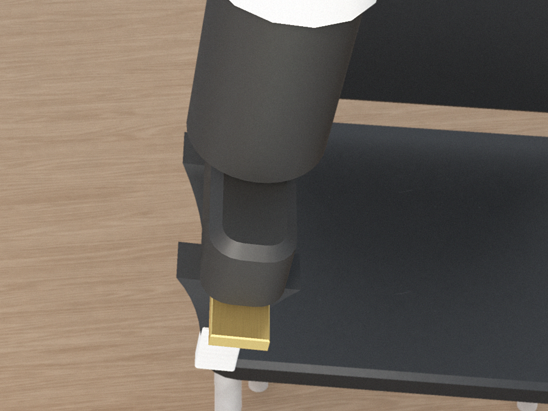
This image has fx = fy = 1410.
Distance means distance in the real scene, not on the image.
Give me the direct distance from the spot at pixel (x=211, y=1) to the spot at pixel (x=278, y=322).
1.025 meters

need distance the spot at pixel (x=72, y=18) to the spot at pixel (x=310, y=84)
2.347 meters

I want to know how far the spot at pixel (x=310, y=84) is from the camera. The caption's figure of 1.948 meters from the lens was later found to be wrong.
0.443 meters

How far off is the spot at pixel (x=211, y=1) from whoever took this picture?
0.438 meters

